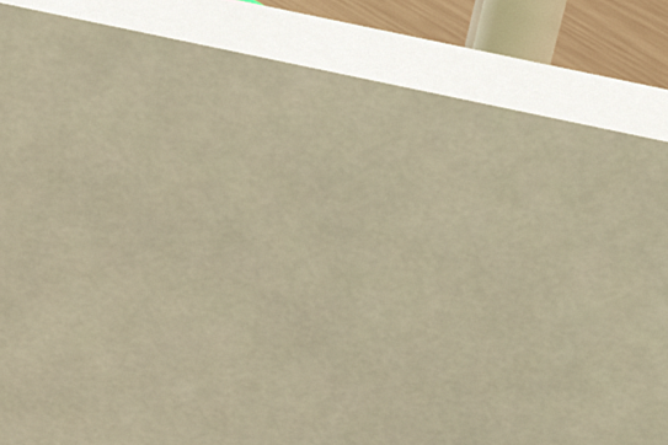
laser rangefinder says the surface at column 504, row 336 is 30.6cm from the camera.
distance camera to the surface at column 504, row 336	30.6cm
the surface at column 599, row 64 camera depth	165.9cm
